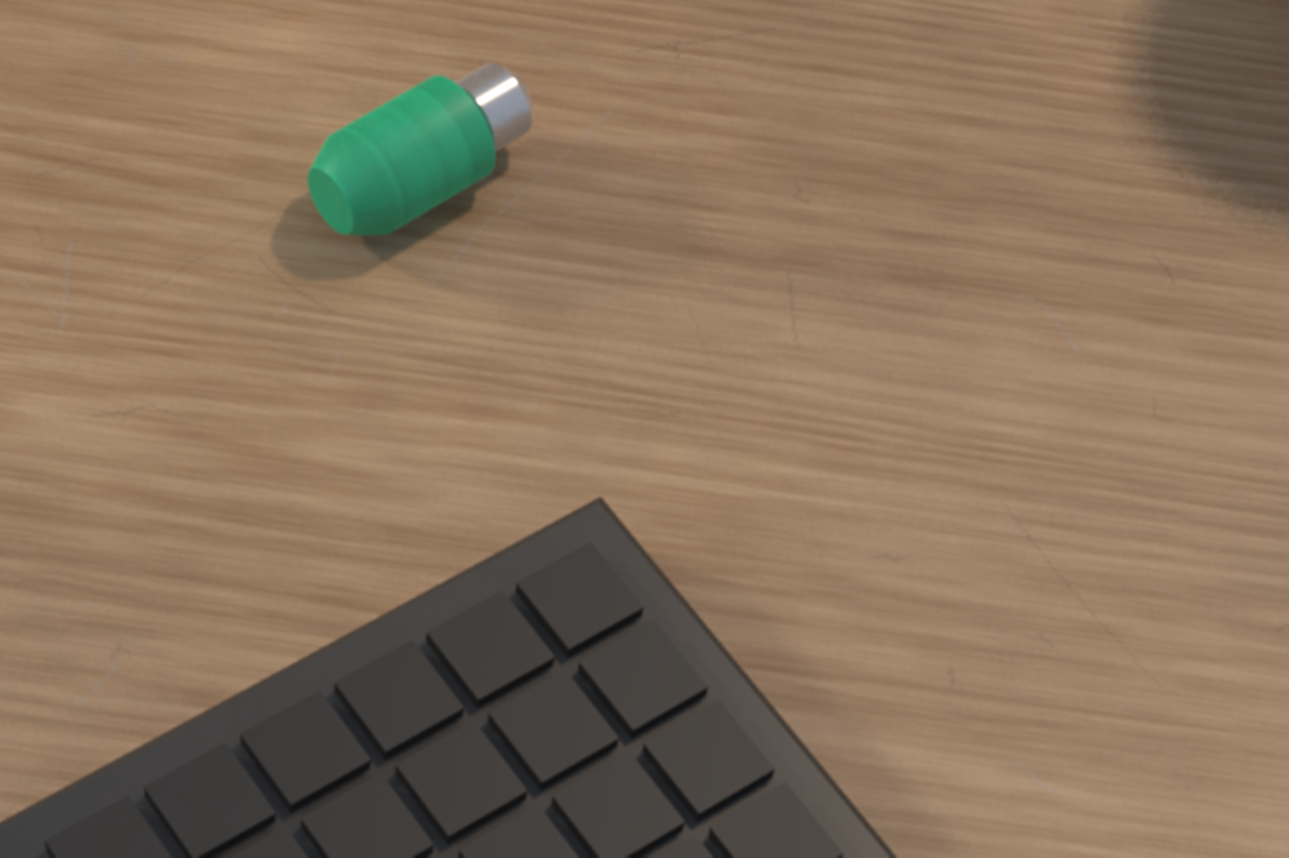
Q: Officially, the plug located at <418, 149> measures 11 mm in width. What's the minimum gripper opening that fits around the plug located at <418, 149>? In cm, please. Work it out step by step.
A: Real size ≈ 1.1 cm, as given
So the width is 1.1 cm.
